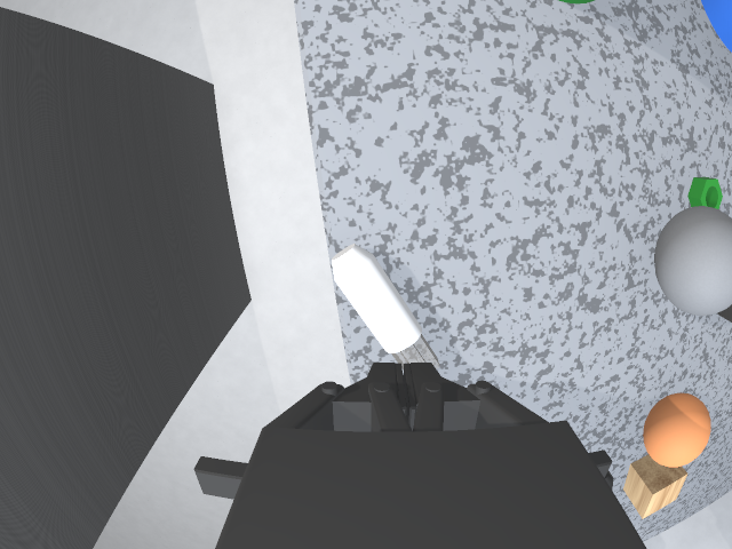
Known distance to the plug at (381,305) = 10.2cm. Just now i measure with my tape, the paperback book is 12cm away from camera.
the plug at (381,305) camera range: 10.2cm
